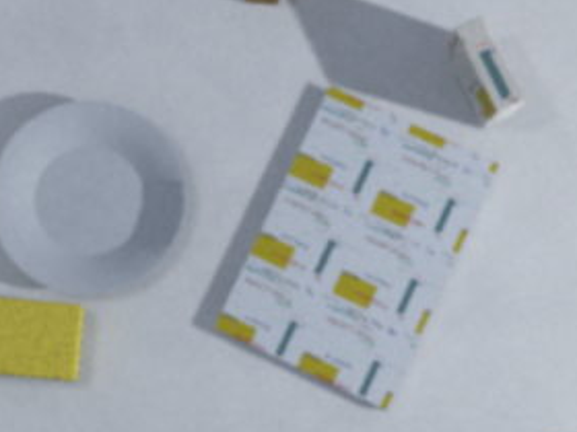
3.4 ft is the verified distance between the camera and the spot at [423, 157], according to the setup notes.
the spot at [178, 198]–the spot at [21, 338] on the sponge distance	0.4 ft
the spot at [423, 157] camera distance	3.4 ft
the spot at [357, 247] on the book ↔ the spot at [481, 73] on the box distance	0.4 ft
